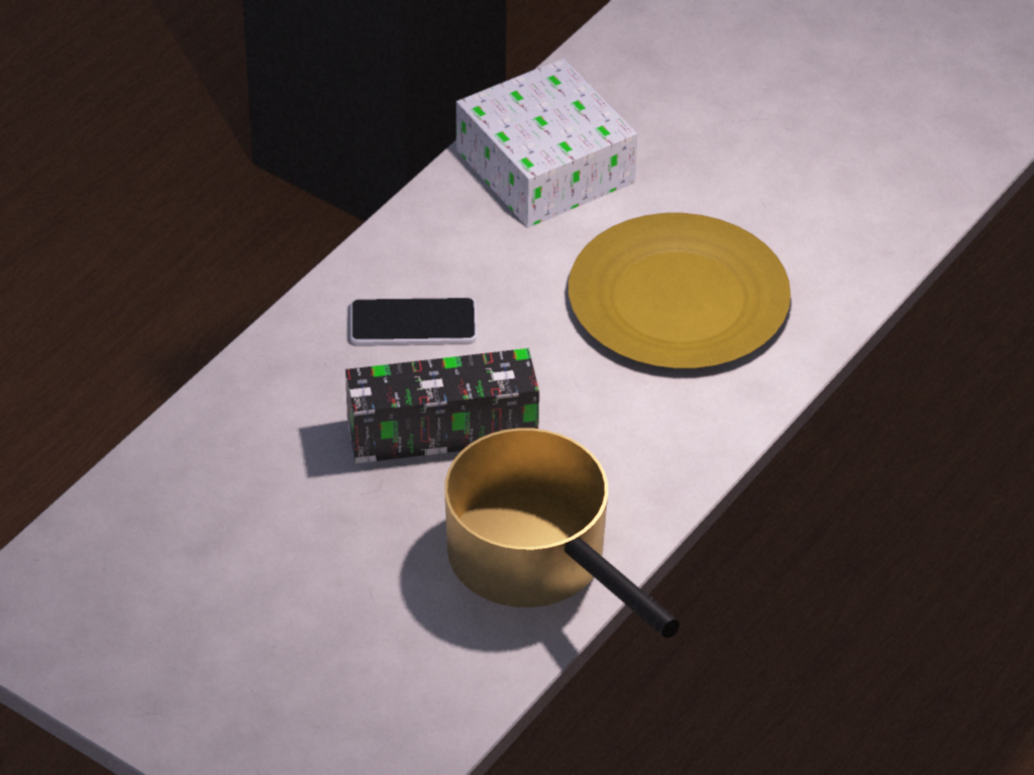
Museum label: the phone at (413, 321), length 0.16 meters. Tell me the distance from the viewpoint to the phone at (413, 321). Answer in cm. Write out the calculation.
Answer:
Physical span = 16.0 cm (your figure)
Edge pixels: (350, 322), (475, 320)
Apparent span = sqrt((475 - 350)^2 + (322 - 320)^2) = 125 px
Focal length ≈ 3310 px
Depth = focal length * physical span / apparent span = 3310 * 16.0 / 125 = 423.7 cm
